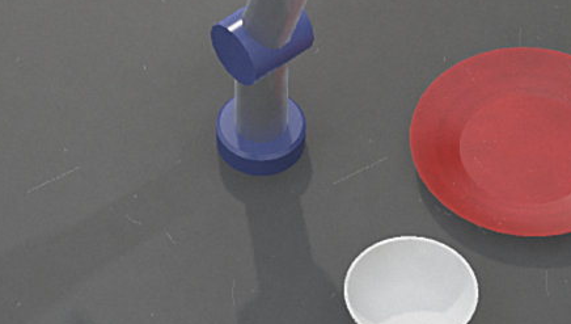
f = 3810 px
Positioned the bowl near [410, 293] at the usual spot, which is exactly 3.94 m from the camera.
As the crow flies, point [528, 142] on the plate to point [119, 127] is 0.44 m.
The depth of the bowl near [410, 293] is 3.94 m.
